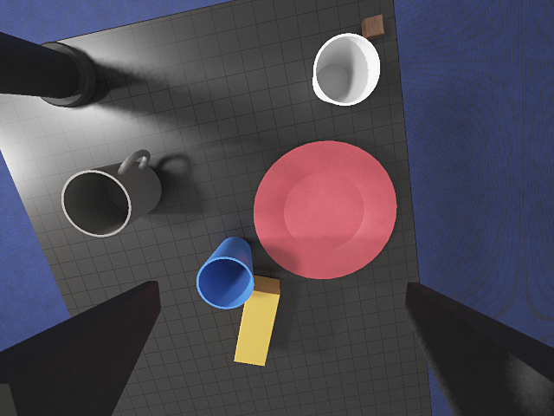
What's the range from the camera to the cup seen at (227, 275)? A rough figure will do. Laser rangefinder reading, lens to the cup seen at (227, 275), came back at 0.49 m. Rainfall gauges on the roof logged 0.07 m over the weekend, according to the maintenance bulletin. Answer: 0.49 m.
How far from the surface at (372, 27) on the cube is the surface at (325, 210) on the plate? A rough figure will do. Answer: 0.26 m.
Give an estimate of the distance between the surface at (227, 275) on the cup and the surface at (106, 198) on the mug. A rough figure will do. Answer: 0.22 m.
